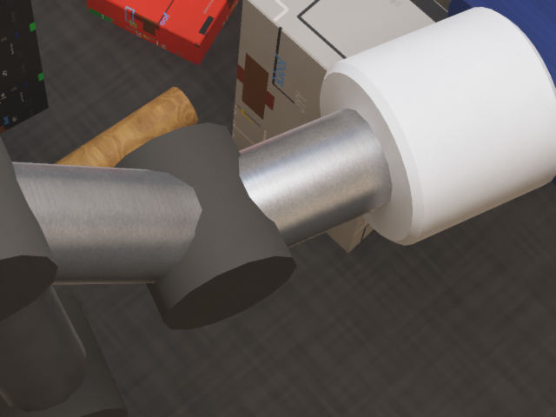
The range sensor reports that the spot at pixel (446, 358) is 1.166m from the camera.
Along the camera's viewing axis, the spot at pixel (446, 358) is 1.166m out.
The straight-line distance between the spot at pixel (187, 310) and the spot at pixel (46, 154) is 0.49m.
